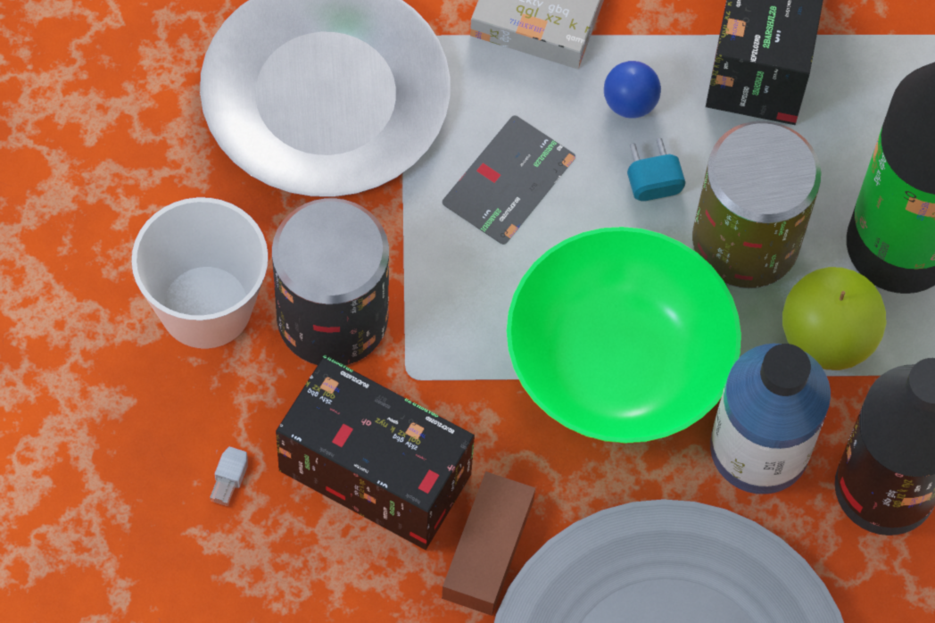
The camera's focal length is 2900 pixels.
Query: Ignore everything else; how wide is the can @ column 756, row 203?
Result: approx. 0.07 metres
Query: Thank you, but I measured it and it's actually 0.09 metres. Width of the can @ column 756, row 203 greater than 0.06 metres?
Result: yes
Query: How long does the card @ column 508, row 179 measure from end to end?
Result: approx. 0.1 metres
